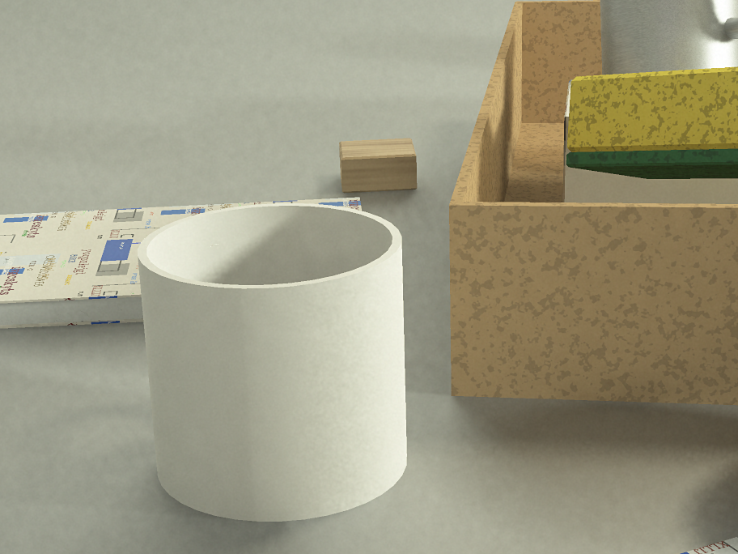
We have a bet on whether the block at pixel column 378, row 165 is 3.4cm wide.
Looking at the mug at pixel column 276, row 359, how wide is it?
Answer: 8.4cm
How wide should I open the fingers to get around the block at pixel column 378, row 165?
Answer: 4cm
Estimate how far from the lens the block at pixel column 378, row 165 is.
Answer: 83.9cm
